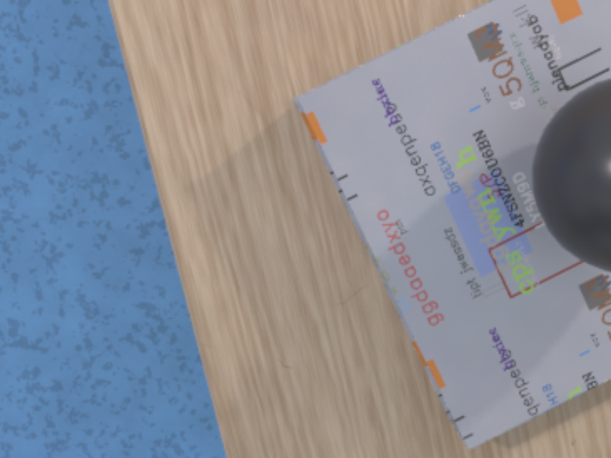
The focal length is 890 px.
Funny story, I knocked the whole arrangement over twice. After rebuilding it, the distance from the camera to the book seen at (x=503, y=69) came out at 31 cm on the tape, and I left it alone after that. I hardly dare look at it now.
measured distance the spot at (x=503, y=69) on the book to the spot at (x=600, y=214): 7.3 cm
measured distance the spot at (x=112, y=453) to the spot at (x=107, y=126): 37.6 cm
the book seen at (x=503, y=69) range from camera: 31 cm
